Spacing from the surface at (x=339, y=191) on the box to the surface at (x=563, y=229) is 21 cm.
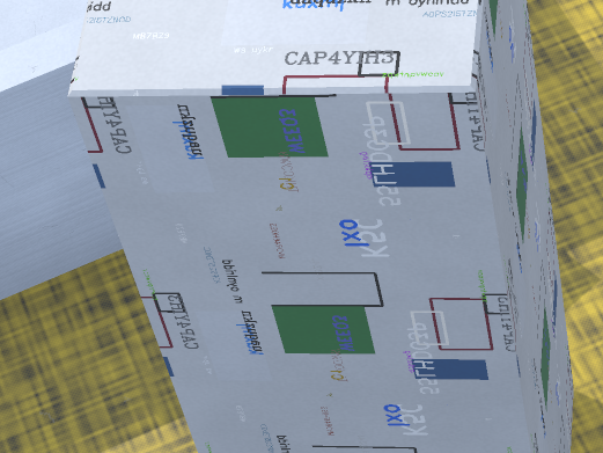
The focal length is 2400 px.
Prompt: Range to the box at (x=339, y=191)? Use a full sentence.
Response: The range from the camera to the box at (x=339, y=191) is 40.9 cm.

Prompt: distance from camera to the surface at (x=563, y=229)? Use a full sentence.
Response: The camera sees the surface at (x=563, y=229) at a depth of 61 cm.

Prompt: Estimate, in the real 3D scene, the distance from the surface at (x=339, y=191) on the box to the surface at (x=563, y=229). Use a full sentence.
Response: Measured point to point, the surface at (x=339, y=191) on the box and the surface at (x=563, y=229) are 21 cm apart.

